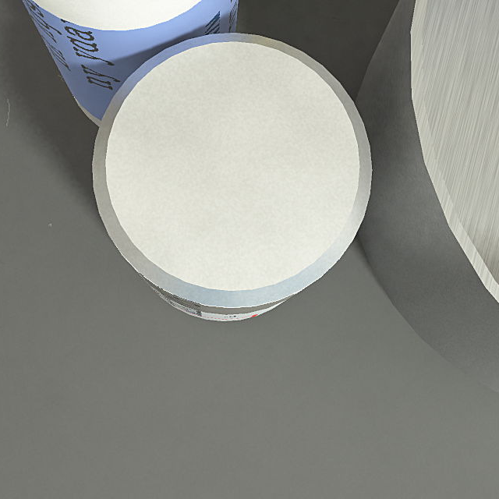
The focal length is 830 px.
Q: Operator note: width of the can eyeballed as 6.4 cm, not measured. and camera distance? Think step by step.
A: True size ≈ 7.3 cm
Edge pixels: (116, 247), (347, 93)
Size in the image = √((347 − 116)² + (247 − 93)²) = 278 px
Depth = focal length × true size ÷ size in the image = 830 × 7.3 ÷ 278 = 21.8 cm
